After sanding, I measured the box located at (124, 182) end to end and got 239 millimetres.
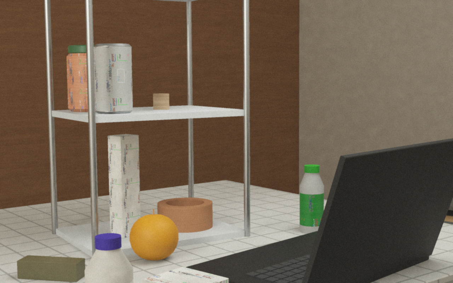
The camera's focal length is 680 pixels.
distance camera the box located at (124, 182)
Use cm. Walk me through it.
Actual size ≈ 23.9 cm (given)
Opposite edges: (123, 134), (125, 237)
Size in the image = √((125 - 123)² + (237 - 134)²) = 103 px
Distance = focal length × actual size / size in the image = 680 × 23.9 / 103 = 157.8 cm
